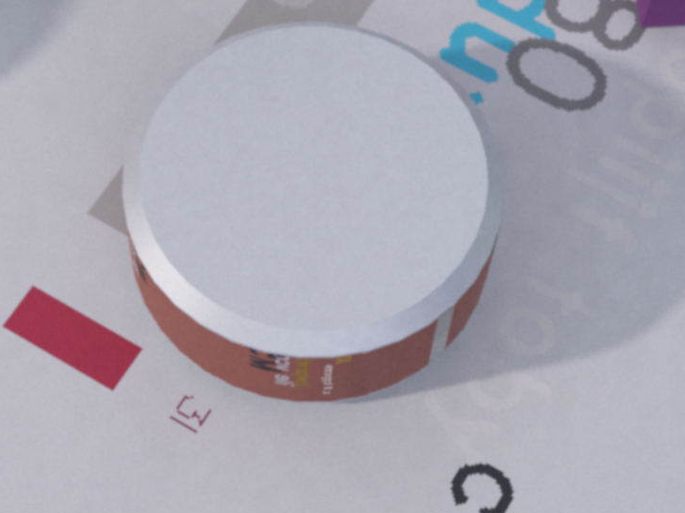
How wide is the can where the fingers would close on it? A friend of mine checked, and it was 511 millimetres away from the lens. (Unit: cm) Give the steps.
Distance from the camera ≈ 51.1 cm (your figure)
Opposite edges: (124, 212), (501, 212)
Size in the image = 501 − 124 = 377 px
Focal length ≈ 1750 px
Actual size = distance from the camera × size in the image ÷ focal length = 51.1 × 377 ÷ 1750 = 11.0 cm
